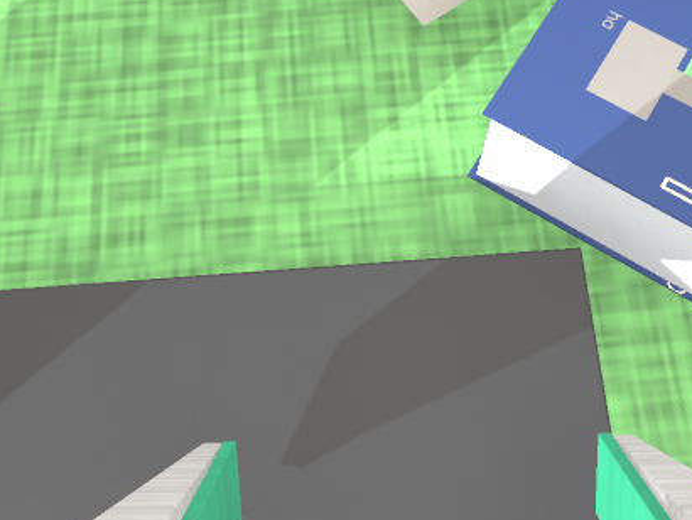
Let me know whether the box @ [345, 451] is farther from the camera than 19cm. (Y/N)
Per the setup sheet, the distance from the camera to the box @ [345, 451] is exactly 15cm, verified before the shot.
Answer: N
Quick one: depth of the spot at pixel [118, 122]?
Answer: The camera is 21cm from the spot at pixel [118, 122].
